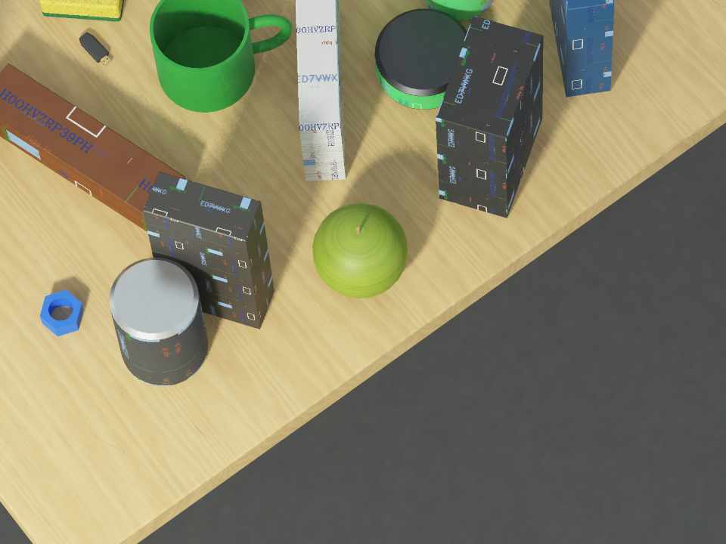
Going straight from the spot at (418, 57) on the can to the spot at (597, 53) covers 0.16 m.
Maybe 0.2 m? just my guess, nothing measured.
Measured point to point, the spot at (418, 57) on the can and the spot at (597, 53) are 0.16 m apart.
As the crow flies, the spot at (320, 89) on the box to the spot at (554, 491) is 0.75 m.
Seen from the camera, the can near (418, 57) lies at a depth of 3.35 m.
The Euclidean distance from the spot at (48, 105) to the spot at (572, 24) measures 0.46 m.
